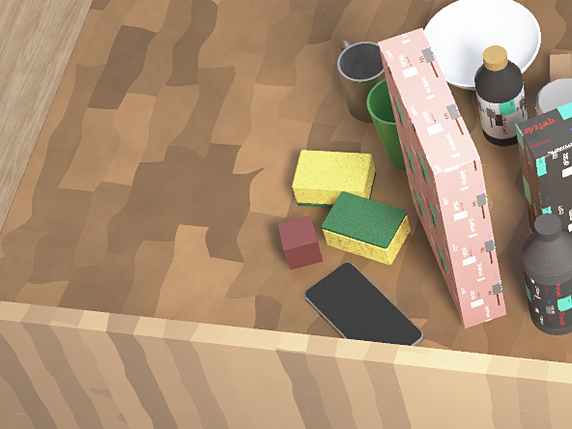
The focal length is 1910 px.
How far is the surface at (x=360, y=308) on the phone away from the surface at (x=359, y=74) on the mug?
35 cm
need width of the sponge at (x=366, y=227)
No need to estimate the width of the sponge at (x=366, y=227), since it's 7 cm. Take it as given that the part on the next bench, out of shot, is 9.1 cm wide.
7 cm
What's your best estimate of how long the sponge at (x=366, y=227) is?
10 cm
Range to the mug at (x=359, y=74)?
256 cm
